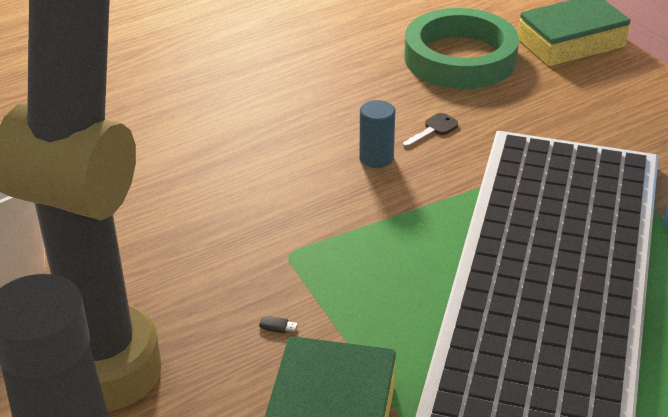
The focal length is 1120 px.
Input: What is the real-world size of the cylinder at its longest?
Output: Around 5.4 centimetres
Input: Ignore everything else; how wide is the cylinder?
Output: Around 2.7 centimetres
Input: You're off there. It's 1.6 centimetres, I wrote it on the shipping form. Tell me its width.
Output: 1.6 centimetres
